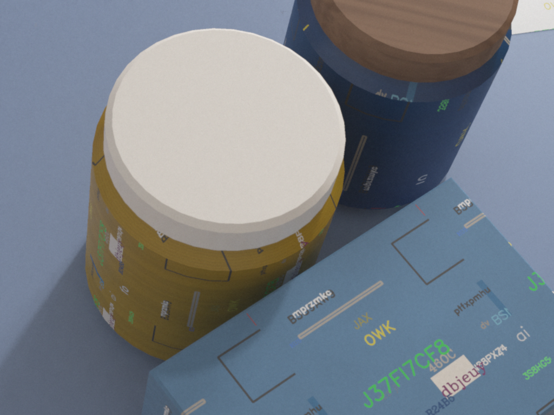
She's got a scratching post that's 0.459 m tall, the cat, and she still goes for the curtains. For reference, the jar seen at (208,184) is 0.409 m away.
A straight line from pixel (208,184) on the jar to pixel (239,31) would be 0.056 m long.
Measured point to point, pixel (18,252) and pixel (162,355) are 0.066 m apart.
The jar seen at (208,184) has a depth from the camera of 0.409 m.
